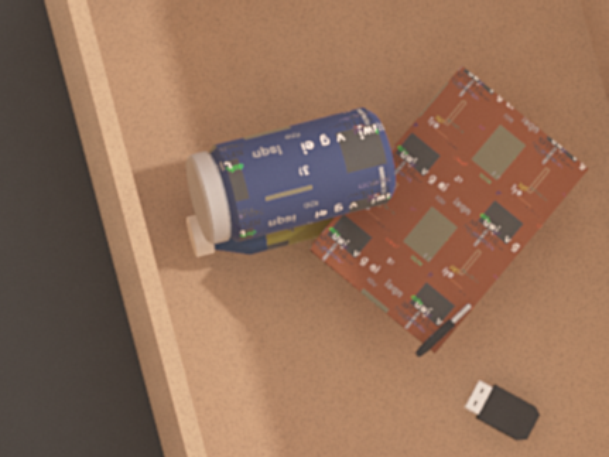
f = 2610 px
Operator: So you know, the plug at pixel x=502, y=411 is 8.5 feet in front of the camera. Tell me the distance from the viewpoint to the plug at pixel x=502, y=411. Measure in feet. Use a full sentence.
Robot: The distance between the lens and the plug at pixel x=502, y=411 is 8.5 feet.
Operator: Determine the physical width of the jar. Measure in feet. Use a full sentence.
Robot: The span of the jar from edge to edge is 0.3 feet.
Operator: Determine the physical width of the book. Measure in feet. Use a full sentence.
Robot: The physical width of the book comes out to 0.5 feet.
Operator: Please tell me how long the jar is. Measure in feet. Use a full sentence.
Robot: The overall length of the jar works out to 0.6 feet.
